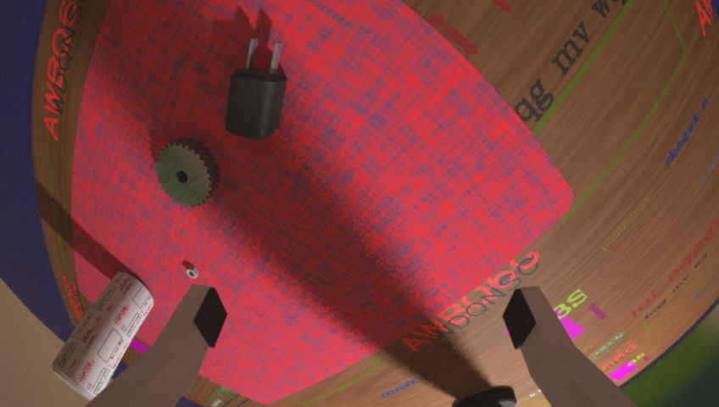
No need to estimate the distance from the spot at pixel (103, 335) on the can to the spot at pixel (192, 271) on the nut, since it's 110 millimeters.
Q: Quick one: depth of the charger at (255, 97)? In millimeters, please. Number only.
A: 119
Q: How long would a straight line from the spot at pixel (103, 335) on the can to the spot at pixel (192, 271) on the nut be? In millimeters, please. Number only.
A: 110
